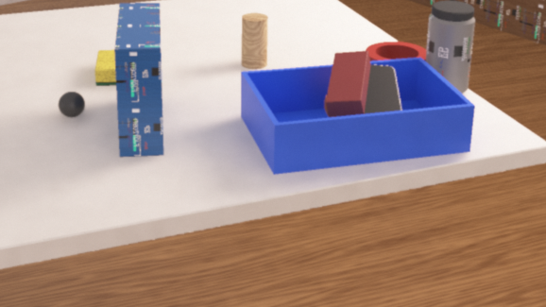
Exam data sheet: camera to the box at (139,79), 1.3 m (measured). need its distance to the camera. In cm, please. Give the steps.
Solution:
Depth ~ 130.0 cm (from the question)
Answer: 130.0 cm
